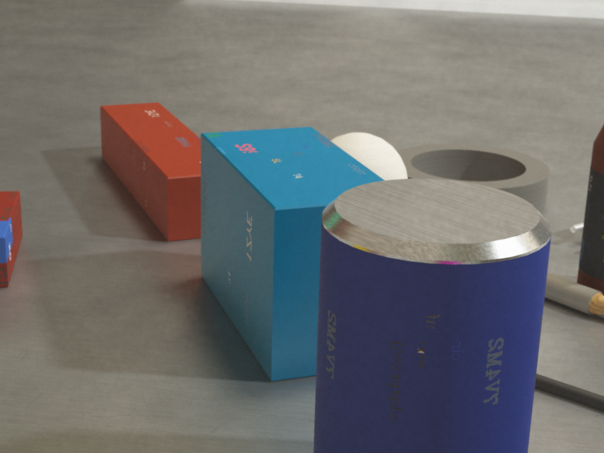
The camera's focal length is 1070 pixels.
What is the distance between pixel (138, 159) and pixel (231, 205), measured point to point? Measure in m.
0.189 m
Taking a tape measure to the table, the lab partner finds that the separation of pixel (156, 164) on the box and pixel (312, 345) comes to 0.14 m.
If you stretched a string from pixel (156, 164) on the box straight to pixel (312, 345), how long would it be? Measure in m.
0.14 m
